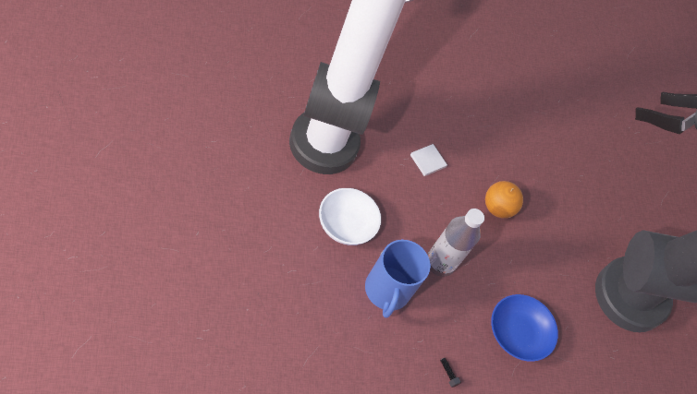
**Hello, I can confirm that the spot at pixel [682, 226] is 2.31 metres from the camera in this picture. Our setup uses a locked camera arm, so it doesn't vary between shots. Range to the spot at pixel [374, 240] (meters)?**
That's 2.08 metres.

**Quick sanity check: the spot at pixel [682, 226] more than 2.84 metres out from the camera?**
Nope.

